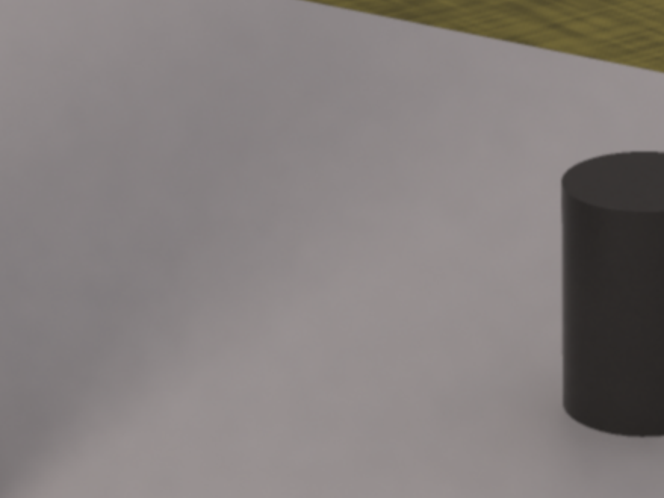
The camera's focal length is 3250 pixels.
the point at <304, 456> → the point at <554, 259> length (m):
0.074
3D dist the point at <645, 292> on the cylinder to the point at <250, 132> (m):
0.133
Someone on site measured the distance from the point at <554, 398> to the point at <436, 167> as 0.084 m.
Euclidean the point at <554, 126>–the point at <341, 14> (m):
0.067
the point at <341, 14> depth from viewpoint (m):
0.557
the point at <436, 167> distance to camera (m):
0.488
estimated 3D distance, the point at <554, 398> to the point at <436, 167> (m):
0.084
